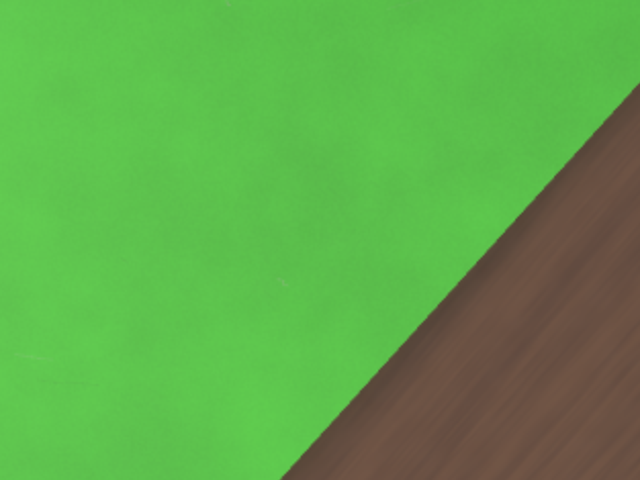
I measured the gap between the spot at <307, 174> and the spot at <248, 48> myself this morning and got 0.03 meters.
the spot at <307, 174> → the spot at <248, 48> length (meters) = 0.03
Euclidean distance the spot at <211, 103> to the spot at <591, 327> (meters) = 0.098
